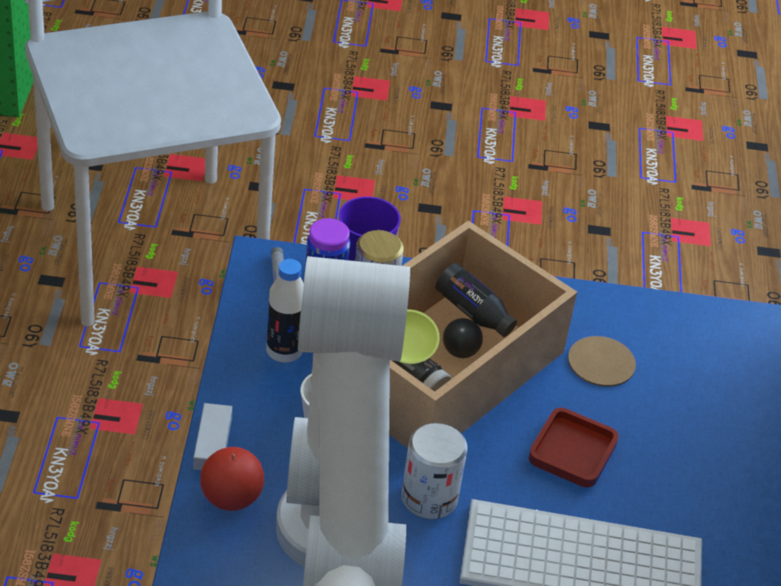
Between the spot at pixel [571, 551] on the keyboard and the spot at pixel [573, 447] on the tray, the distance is 0.19 m.
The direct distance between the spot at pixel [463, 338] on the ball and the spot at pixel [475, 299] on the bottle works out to 0.06 m.
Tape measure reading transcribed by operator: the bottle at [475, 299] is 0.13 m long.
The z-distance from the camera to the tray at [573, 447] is 2.35 m.
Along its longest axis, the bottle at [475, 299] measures 0.13 m.
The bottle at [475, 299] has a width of 0.05 m.
